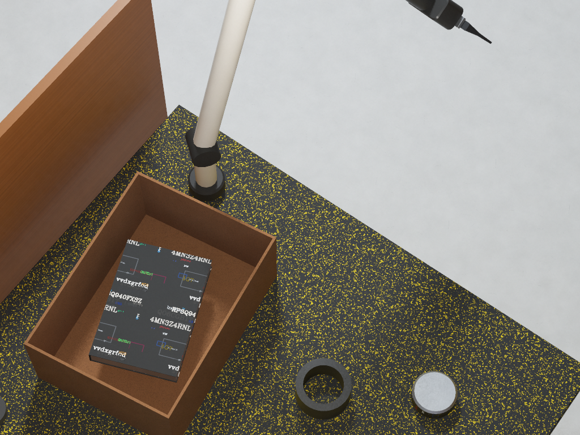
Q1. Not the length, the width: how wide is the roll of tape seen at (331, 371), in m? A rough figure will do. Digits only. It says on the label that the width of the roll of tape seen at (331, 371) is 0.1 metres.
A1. 0.1

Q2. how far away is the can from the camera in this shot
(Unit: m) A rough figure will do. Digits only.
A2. 2.6

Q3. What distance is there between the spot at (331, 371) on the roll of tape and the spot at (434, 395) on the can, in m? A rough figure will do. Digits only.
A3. 0.2

